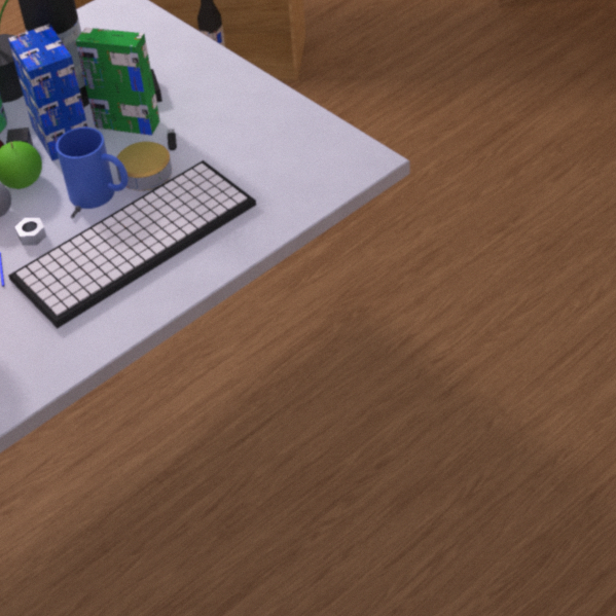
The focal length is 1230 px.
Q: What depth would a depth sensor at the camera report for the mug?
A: 183 centimetres
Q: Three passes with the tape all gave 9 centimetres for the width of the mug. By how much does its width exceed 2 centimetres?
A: 7 centimetres
